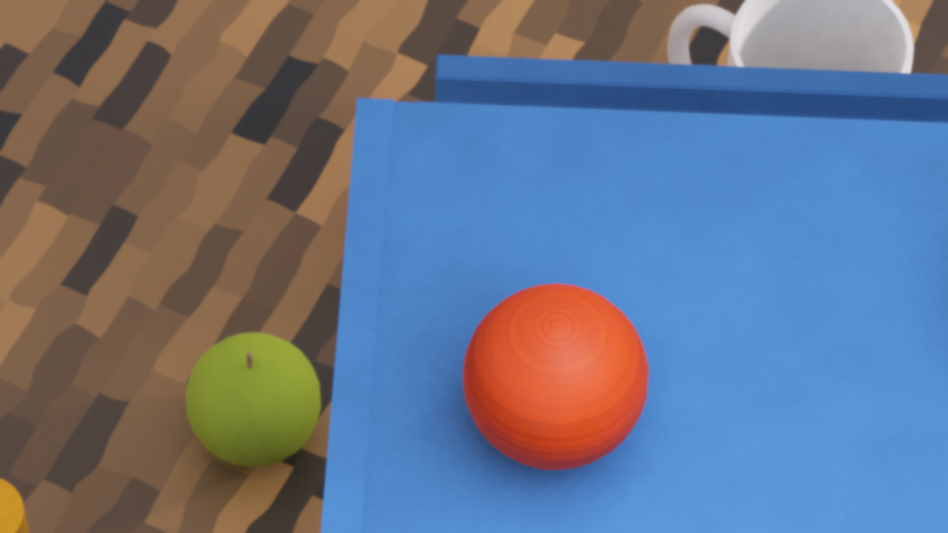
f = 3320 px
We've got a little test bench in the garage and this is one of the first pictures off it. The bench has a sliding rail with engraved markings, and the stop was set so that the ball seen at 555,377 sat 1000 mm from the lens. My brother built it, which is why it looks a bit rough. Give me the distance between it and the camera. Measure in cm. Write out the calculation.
Distance from the camera = 100.0 cm (as stated)
So the depth is 100.0 cm.
